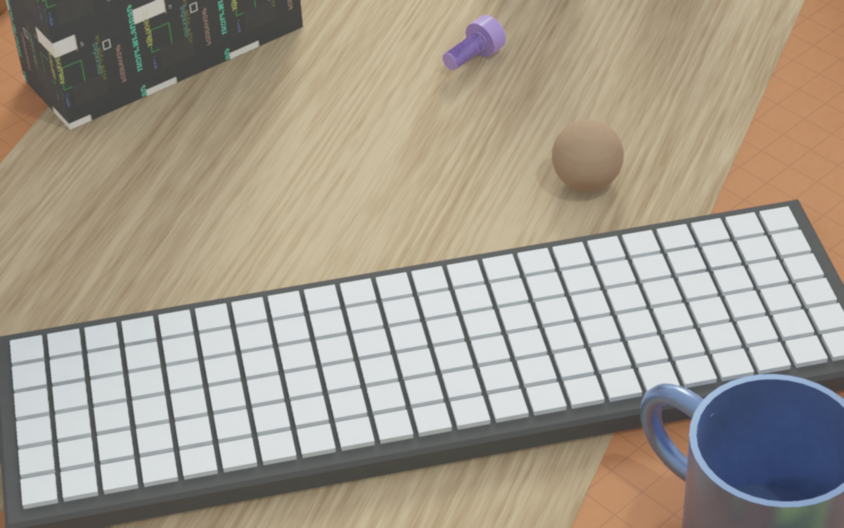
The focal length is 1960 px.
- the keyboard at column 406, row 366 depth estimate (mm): 974
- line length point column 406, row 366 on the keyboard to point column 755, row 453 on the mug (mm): 178
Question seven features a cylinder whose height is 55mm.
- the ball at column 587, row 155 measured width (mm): 39
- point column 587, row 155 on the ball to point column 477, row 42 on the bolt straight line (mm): 141
